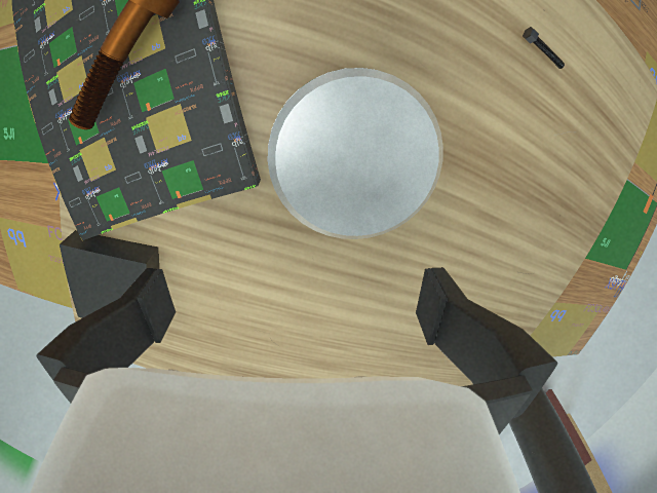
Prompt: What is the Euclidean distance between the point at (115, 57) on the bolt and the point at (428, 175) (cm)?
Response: 16.2

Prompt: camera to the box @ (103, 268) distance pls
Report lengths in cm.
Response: 16.9

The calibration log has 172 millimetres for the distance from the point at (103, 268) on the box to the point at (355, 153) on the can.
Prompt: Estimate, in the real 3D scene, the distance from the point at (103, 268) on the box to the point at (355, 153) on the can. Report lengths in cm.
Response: 17.2

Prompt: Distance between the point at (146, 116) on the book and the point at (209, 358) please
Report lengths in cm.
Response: 19.7

